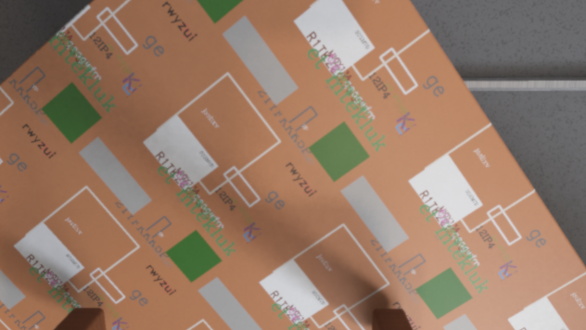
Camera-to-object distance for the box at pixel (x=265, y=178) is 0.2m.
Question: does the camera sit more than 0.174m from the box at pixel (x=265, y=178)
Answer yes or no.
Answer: Yes.

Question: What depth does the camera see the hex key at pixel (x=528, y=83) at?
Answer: Approx. 0.235m.

